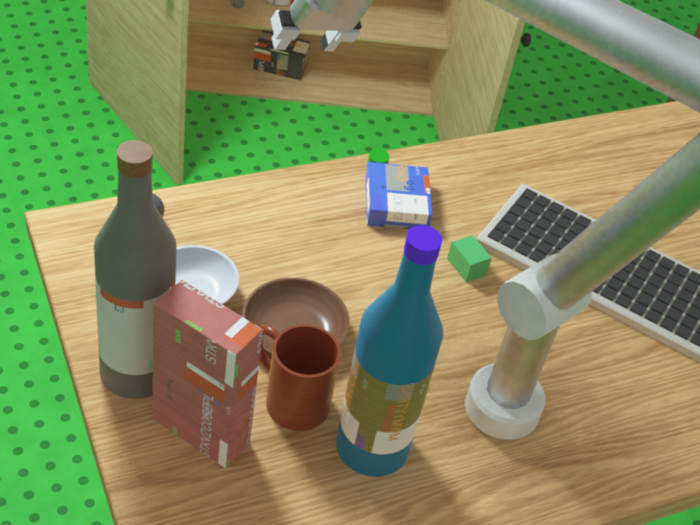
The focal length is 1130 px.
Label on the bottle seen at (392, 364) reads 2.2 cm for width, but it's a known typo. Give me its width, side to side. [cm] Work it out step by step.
Depth ~ 101.7 cm
Edges: (356, 342), (436, 359)
Apparent size = sqrt((436 - 356)**2 + (359 - 342)**2) = 82 px
Real size = depth * apparent size / focal length = 101.7 * 82 / 1130 = 7.4 cm
